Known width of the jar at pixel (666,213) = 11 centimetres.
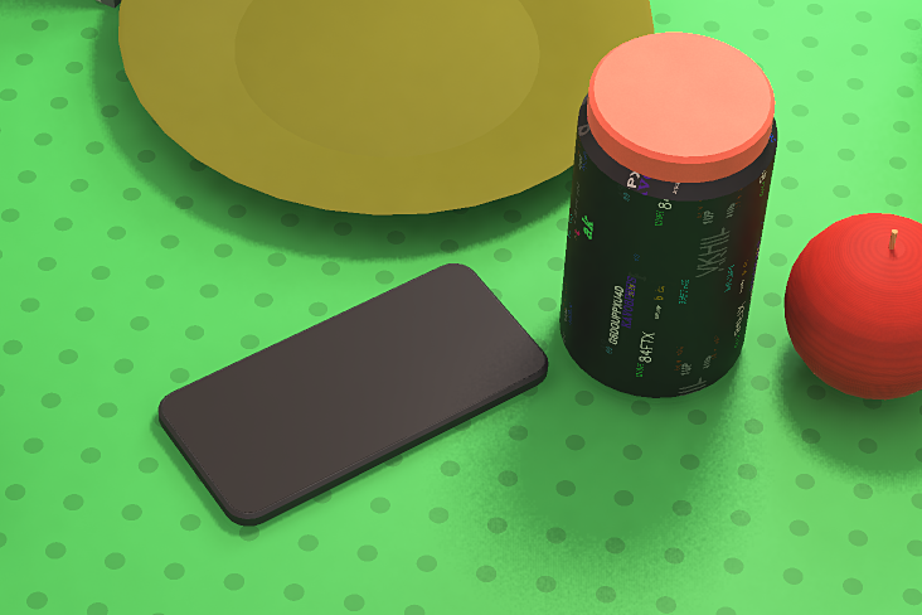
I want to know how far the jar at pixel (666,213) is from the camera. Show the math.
Real size = 11.0 cm (your figure)
Endpoints: (569, 206), (764, 224)
Size in pixels = sqrt((764 - 569)^2 + (224 - 206)^2) = 196 px
Focal length: about 2650 px
Distance from the camera = focal length * real size / size in pixels = 2650 * 11.0 / 196 = 148.7 cm
